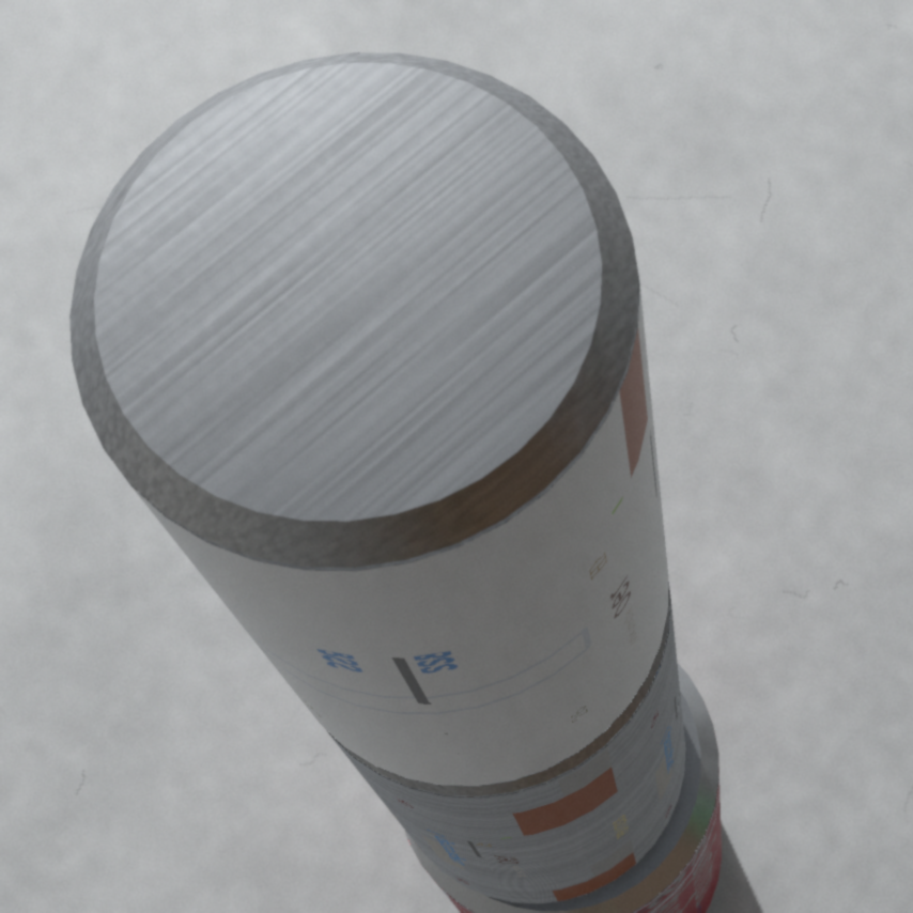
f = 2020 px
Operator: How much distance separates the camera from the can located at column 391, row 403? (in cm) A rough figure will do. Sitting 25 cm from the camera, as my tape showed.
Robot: The stated value is 25 cm.
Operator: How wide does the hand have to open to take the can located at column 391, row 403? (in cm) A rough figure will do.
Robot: 7 cm wide.
